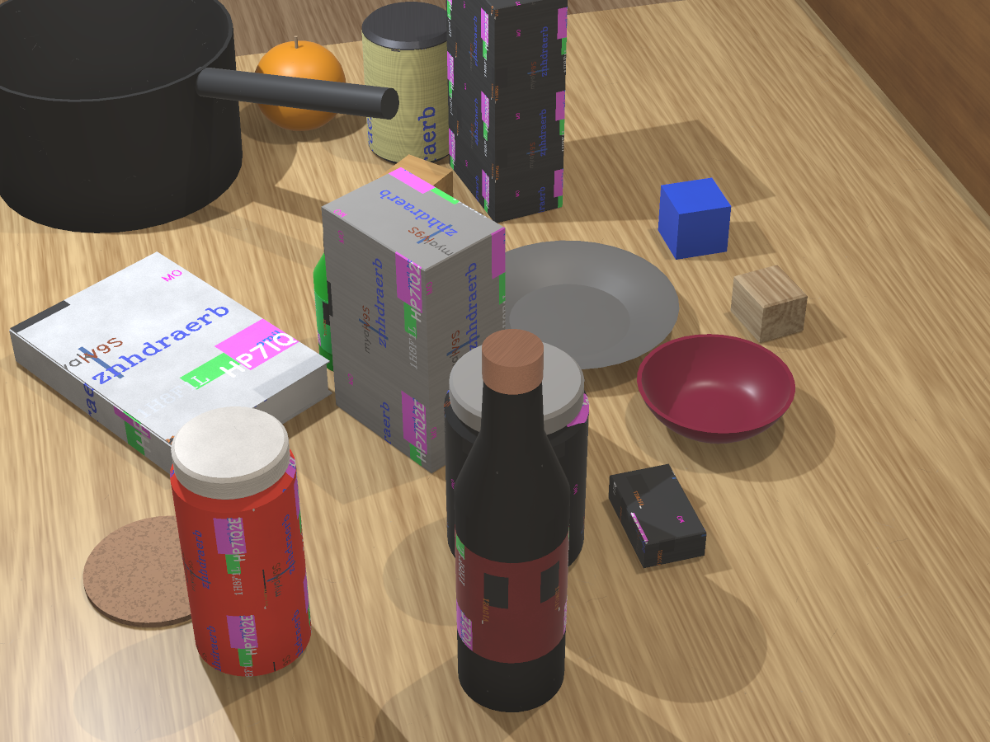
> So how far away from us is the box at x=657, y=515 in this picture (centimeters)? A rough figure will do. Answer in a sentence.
It's about 108 cm away.
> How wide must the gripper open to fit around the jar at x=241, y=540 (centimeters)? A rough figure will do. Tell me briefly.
Probably around 6 cm.
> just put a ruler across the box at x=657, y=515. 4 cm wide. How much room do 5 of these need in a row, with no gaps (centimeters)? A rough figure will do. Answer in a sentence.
That comes to 20 cm.
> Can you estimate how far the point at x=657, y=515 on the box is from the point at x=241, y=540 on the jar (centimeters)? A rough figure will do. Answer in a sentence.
It comes to 25 cm.
